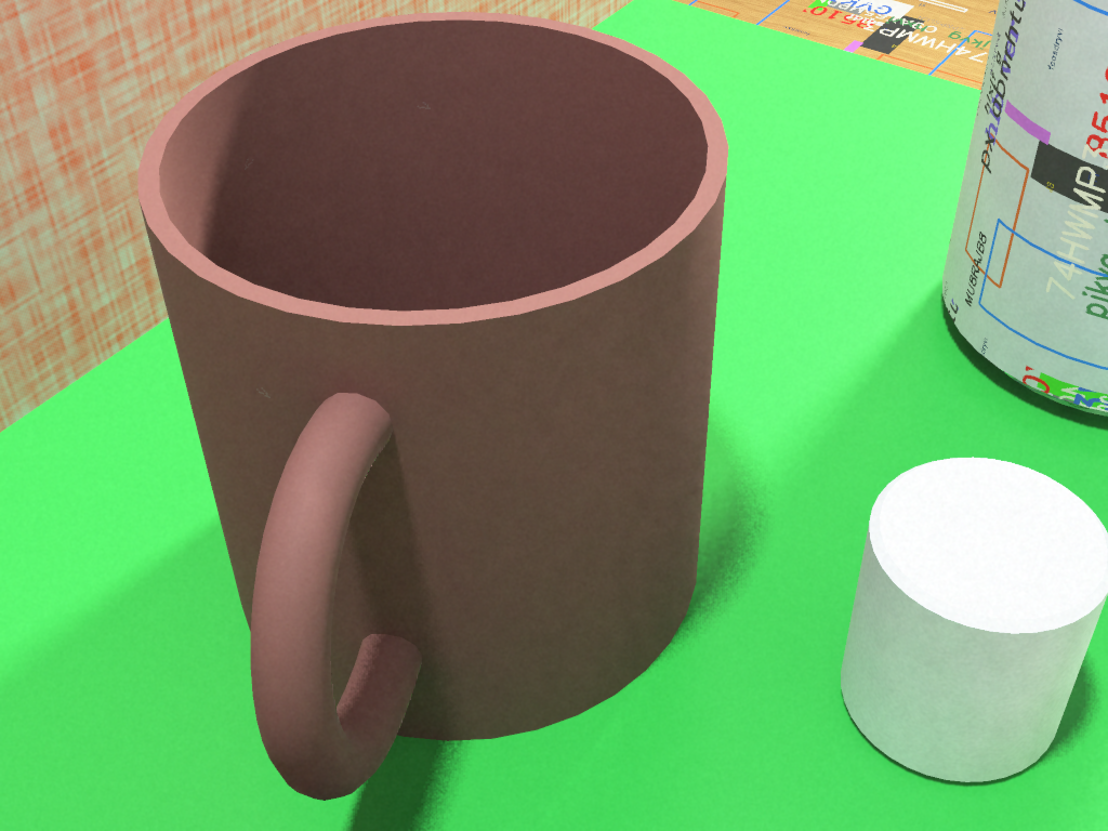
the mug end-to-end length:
4.8 inches
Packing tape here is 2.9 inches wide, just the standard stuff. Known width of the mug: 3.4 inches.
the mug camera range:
7.8 inches
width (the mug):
3.4 inches
